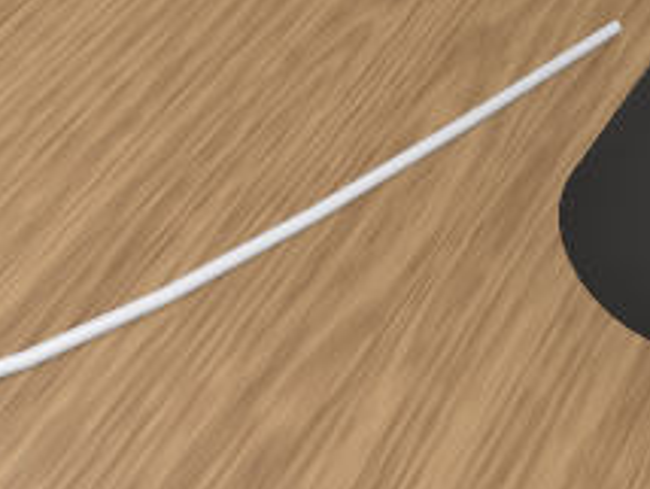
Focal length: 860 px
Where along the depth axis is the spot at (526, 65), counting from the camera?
266 mm
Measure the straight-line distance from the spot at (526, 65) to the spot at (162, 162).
113 mm
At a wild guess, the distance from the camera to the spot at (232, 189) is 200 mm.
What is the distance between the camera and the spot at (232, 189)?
215 mm
